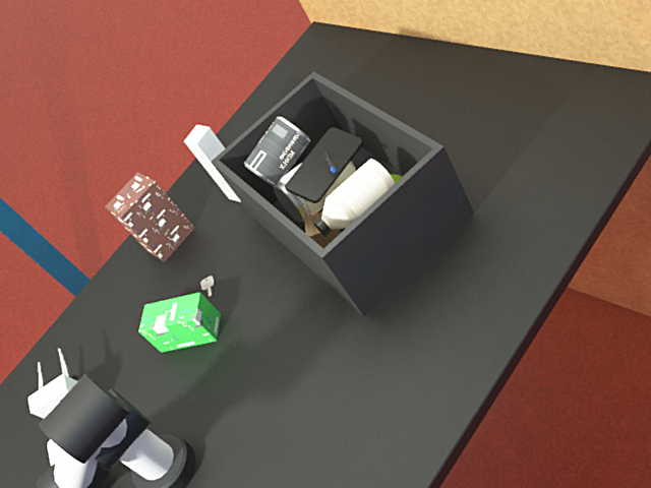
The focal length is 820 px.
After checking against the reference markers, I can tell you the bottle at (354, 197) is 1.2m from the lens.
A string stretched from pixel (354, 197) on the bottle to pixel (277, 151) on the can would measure 0.2m.
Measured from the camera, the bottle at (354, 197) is 1.2m away.
